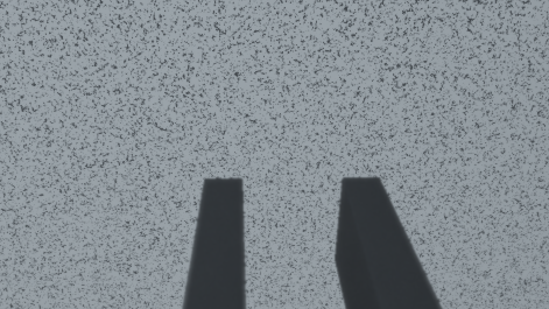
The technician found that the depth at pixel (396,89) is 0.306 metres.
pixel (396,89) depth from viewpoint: 0.306 metres
